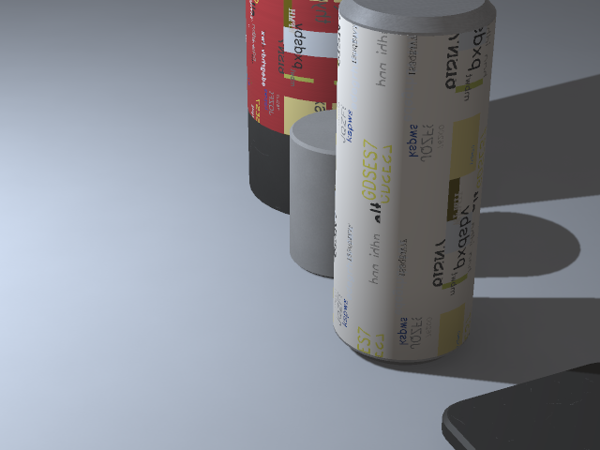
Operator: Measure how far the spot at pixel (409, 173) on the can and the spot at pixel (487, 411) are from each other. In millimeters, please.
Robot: 85 millimeters
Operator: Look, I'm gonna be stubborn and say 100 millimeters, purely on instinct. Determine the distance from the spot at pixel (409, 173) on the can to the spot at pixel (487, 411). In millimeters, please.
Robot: 85 millimeters
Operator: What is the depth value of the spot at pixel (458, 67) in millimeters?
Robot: 383 millimeters
